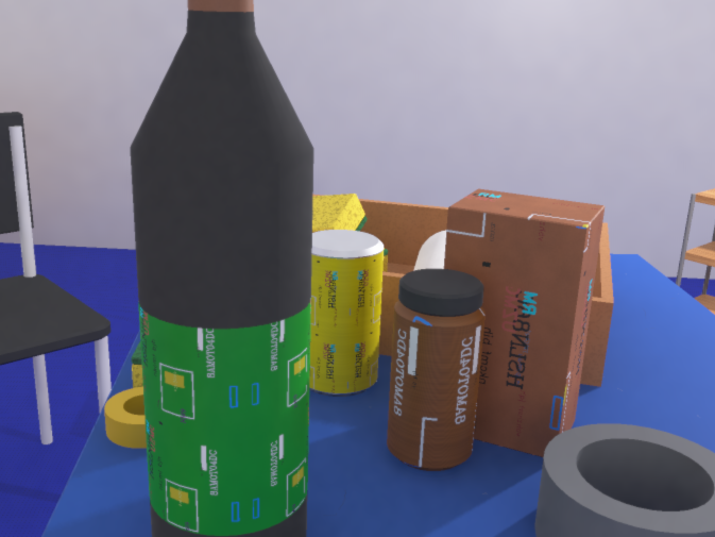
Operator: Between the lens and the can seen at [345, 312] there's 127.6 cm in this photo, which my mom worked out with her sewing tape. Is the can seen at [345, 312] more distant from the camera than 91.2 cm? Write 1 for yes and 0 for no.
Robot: 1
